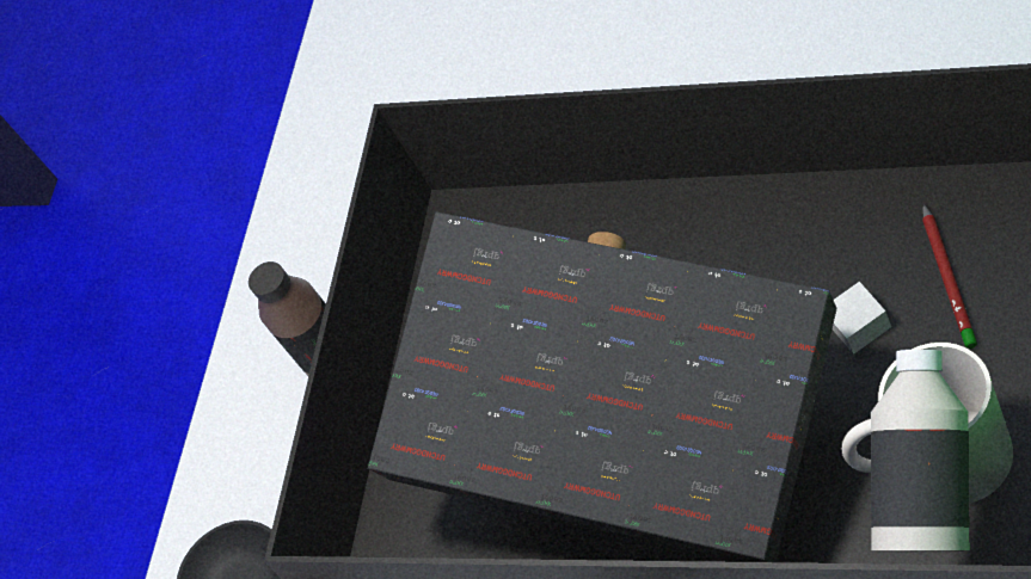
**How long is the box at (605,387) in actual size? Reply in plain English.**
Along its longest axis, the box at (605,387) measures 0.3 meters.

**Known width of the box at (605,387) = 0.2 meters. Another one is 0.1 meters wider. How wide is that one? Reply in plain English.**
Going by the figure you gave, it's 0.3 meters.

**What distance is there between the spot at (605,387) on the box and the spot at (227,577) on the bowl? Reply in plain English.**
Measured point to point, the spot at (605,387) on the box and the spot at (227,577) on the bowl are 0.38 meters apart.

